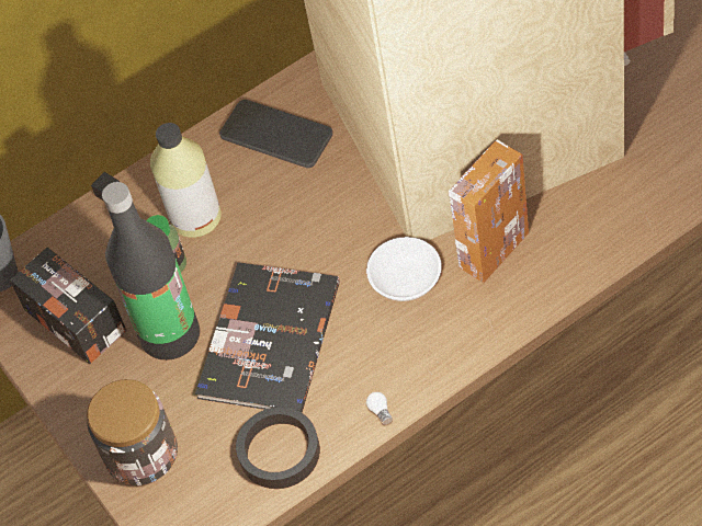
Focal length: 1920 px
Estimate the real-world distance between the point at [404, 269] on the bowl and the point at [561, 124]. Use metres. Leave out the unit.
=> 0.26
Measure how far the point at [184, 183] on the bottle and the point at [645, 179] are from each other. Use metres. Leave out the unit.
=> 0.58
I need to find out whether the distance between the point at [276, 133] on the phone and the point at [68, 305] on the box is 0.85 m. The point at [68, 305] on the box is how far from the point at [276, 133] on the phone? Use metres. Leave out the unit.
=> 0.38
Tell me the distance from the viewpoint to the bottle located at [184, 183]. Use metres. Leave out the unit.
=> 2.35
